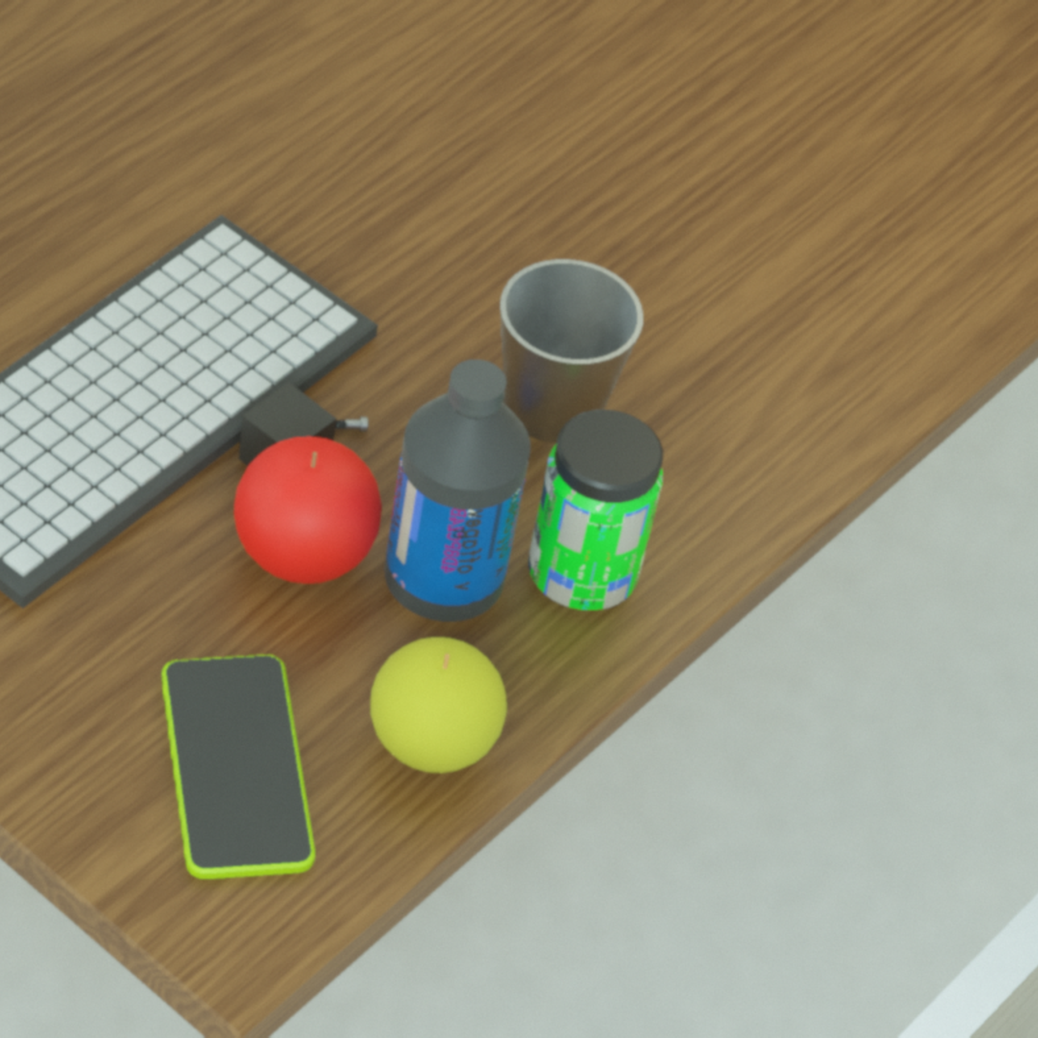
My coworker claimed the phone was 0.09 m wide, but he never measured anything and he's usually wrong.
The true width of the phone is 0.07 m.
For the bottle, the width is 0.07 m.
